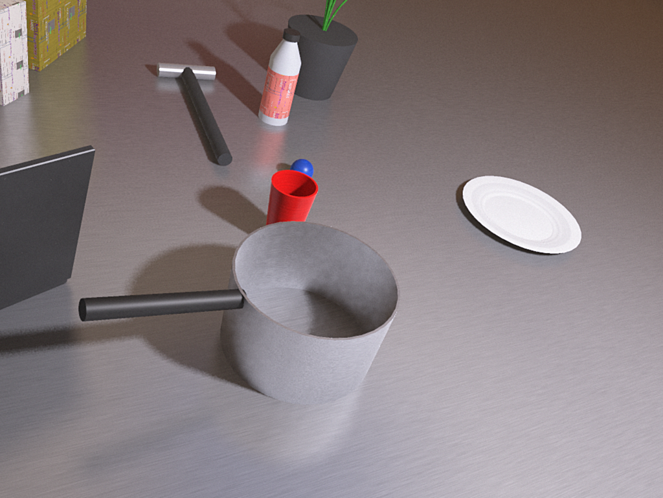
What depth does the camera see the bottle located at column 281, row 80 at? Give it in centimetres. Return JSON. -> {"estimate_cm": 117.8}
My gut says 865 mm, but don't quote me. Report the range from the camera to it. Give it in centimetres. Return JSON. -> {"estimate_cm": 117.8}
